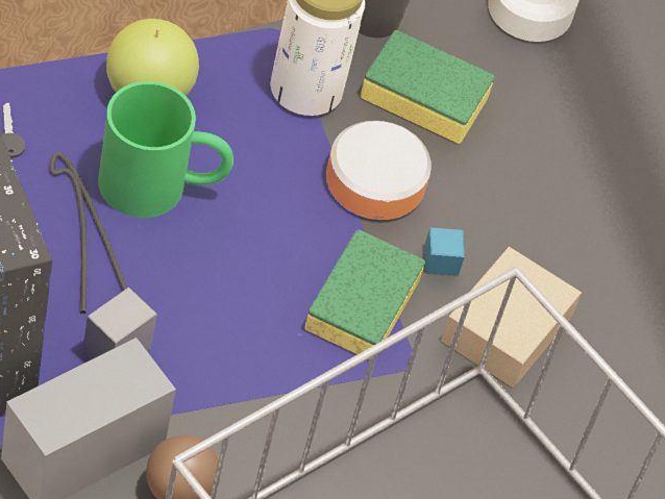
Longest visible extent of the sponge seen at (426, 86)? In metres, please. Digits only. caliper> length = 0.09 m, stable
0.09
